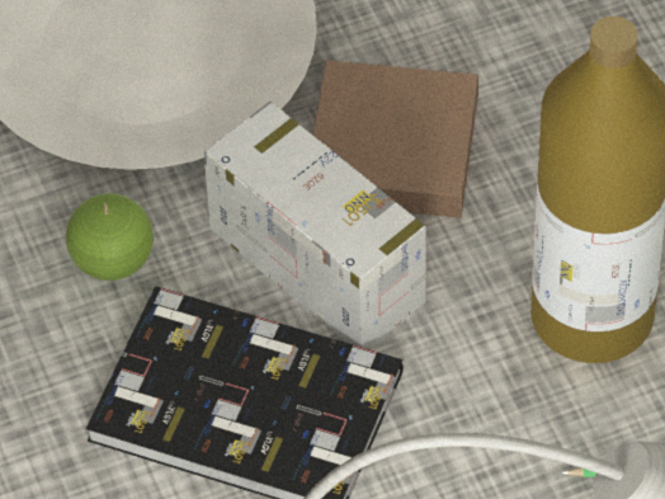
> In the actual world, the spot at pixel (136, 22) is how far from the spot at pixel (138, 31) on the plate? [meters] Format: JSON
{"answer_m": 0.01}
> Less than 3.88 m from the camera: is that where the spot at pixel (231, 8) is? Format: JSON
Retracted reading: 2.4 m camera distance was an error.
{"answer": true}
